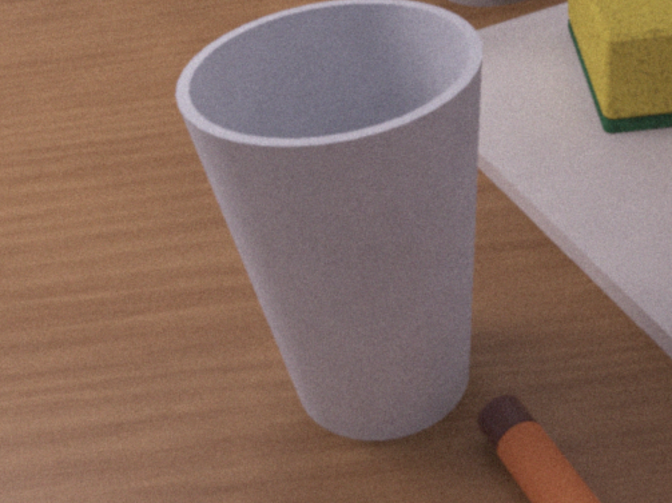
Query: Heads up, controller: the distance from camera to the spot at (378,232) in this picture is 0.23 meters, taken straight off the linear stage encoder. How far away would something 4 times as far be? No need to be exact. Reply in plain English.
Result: That would be 0.92 meters.
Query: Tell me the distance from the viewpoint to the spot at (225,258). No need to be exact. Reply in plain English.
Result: Depth: 0.36 meters.
